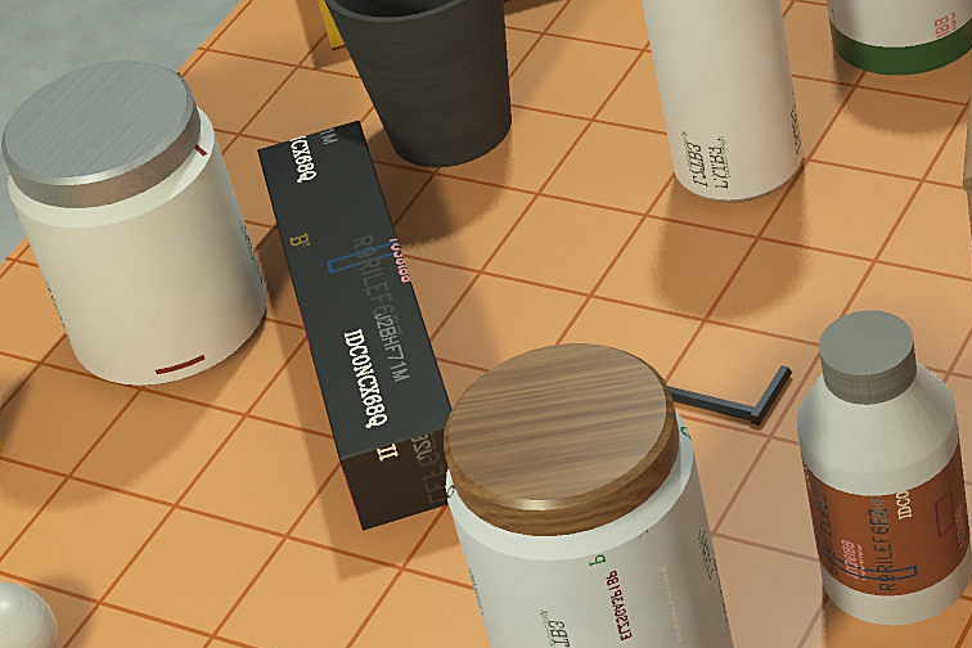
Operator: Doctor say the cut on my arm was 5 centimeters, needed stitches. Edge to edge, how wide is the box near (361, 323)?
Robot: 4 centimeters
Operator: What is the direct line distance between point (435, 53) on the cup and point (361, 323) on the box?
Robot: 13 centimeters
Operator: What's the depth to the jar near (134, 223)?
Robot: 99 centimeters
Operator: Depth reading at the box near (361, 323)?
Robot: 99 centimeters
